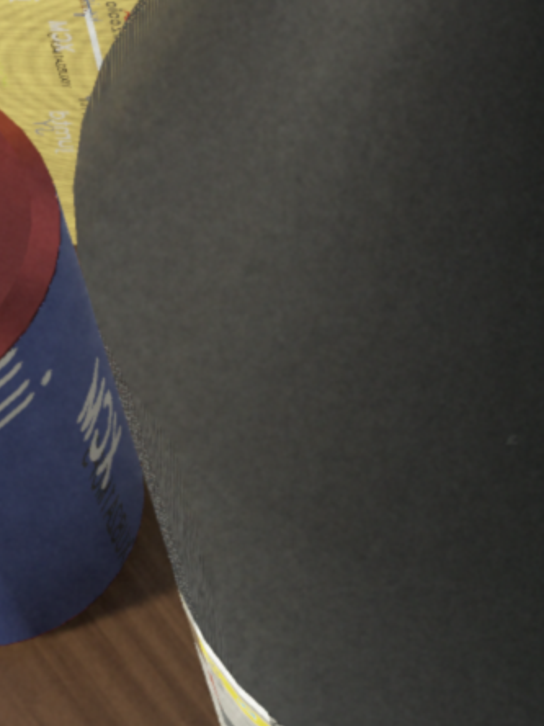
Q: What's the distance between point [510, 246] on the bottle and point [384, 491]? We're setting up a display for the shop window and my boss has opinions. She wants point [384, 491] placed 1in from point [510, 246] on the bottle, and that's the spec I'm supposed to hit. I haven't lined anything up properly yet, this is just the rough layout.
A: 1.1in
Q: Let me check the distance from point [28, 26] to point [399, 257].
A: 9.5in
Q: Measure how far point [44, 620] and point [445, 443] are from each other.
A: 10.1in
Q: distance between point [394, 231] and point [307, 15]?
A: 0.7in
